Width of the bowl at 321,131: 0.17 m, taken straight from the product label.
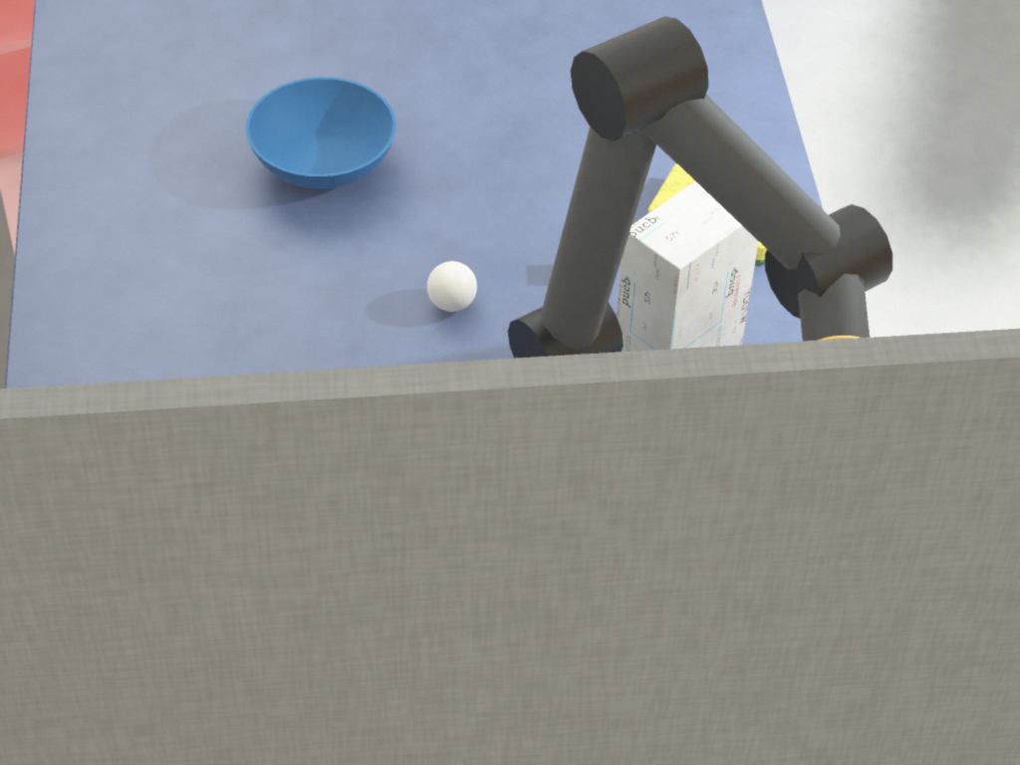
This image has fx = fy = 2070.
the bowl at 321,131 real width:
0.17 m
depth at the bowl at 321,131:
2.44 m
